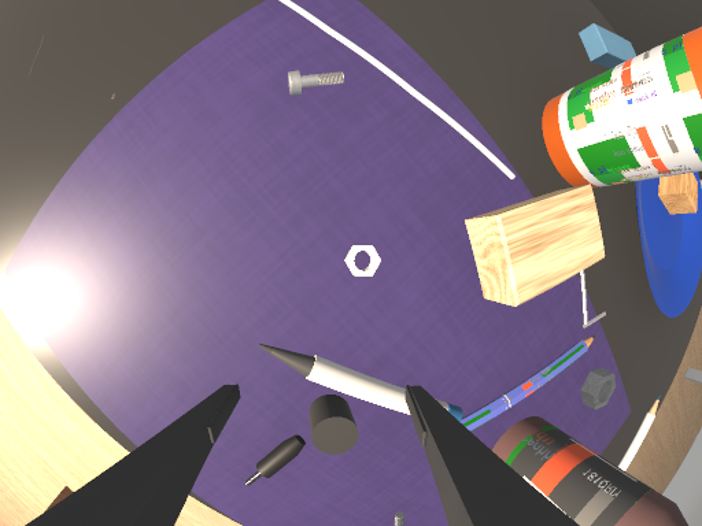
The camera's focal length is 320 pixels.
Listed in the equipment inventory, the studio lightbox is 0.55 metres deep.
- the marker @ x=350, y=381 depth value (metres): 0.13
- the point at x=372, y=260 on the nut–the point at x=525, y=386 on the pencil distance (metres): 0.12
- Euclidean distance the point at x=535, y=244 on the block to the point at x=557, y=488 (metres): 0.12
